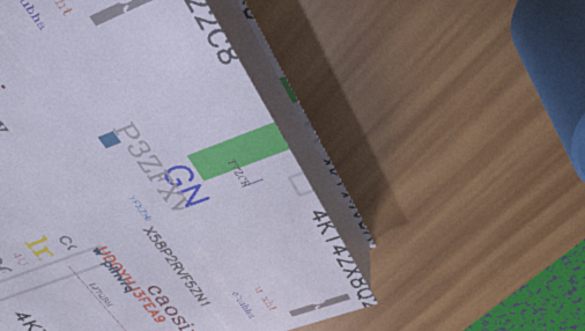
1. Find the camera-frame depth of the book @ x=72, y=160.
8.3 inches
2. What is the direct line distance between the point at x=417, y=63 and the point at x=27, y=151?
5 inches
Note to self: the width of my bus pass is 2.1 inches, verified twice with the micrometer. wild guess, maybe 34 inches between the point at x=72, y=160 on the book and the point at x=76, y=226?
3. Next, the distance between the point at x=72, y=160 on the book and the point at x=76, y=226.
1 inch
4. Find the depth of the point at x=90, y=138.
8.1 inches
